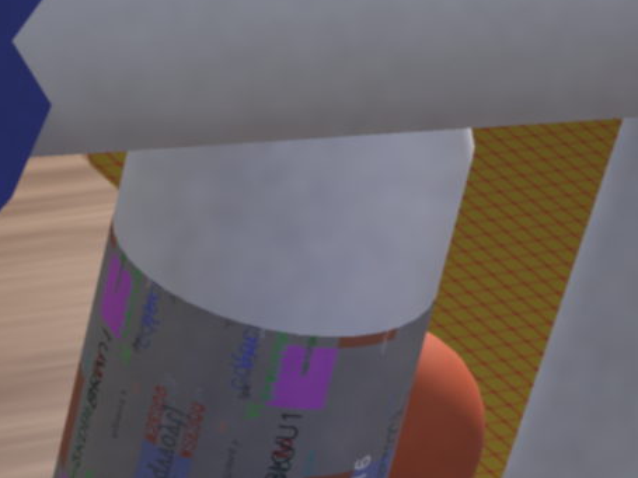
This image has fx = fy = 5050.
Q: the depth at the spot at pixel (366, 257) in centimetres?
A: 111.4
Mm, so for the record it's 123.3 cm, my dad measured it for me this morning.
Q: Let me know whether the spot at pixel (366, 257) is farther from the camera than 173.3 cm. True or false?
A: false
